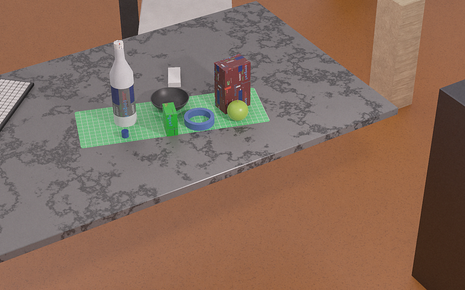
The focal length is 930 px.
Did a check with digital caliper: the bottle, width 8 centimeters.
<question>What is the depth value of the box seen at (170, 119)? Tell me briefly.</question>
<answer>317 centimeters.</answer>
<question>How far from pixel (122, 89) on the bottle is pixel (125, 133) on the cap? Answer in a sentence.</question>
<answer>I get 15 centimeters.</answer>
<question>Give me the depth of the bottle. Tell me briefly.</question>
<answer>Depth: 316 centimeters.</answer>
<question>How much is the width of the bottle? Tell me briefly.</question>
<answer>From what you told me, 8 centimeters.</answer>
